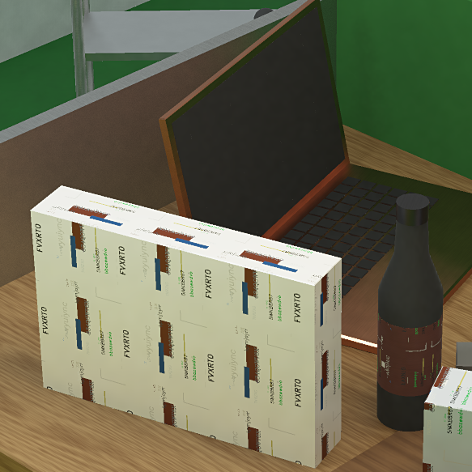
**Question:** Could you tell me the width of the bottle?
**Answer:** 0.06 meters.

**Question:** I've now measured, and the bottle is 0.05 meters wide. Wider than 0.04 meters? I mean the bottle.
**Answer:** Yes.

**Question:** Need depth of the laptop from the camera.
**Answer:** 2.23 meters.

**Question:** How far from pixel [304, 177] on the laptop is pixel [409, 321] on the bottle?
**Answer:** 0.38 meters.

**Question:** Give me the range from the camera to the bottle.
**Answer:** 1.89 meters.

